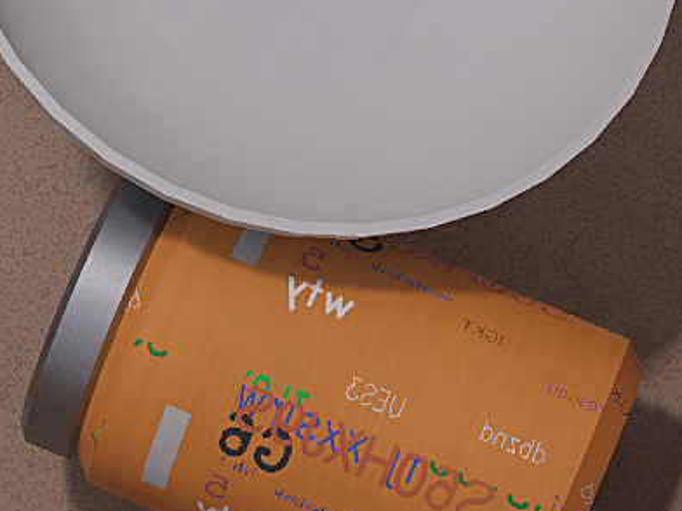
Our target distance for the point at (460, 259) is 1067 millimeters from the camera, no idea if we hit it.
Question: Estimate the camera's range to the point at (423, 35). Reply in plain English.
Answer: Around 1083 millimeters.

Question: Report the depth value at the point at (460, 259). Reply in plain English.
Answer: That's 1108 millimeters.

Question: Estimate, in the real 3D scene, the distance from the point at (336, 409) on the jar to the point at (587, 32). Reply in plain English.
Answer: Close to 117 millimeters.

